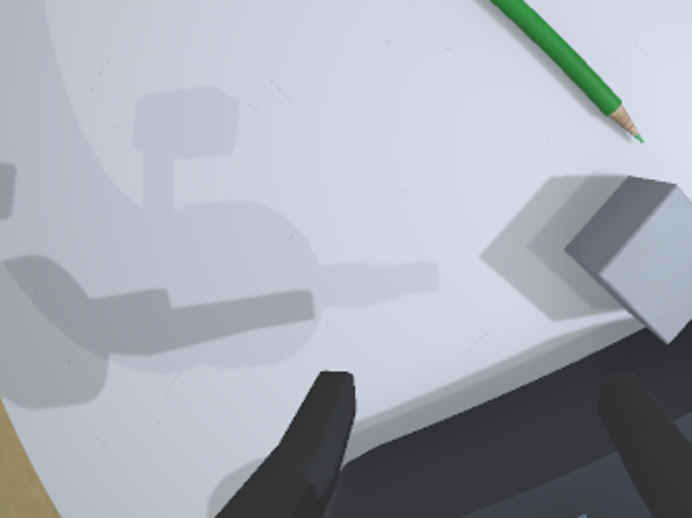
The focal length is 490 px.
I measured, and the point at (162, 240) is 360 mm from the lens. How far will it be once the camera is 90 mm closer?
270 mm.
